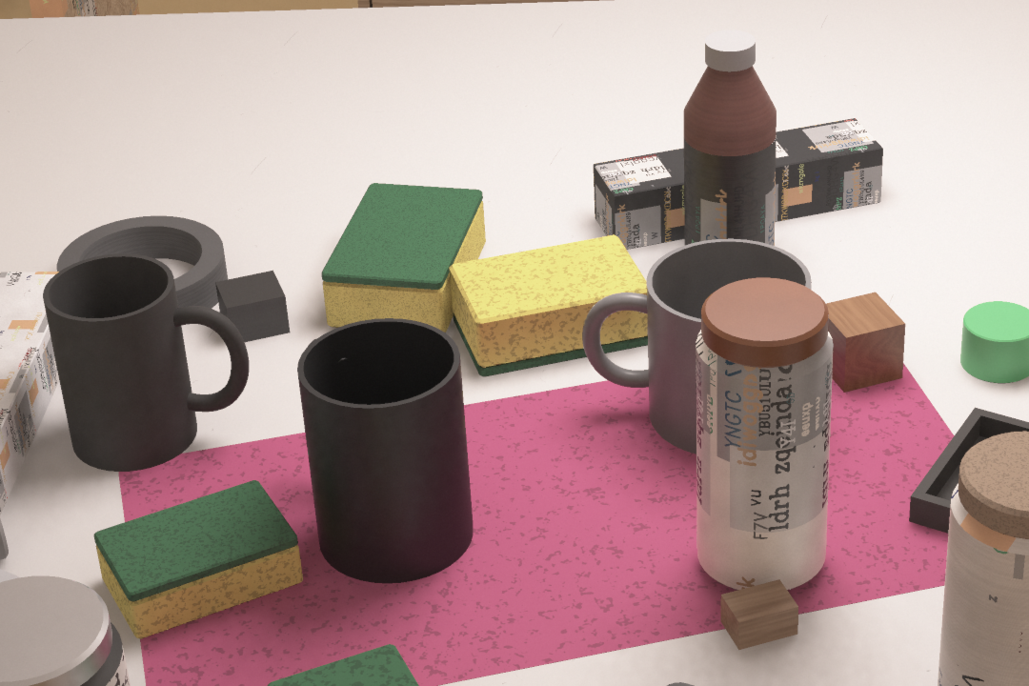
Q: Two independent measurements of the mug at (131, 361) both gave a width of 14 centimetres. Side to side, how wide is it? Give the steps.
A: Actual span: about 14.0 cm (your figure)
There's nothing to calculate: the width is 14.0 cm.
